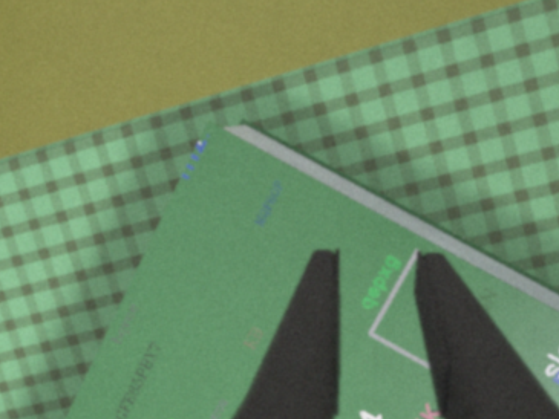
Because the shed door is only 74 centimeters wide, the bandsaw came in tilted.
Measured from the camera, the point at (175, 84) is 98 centimeters away.
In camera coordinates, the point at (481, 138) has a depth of 21.1 centimeters.
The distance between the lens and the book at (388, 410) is 19.5 centimeters.
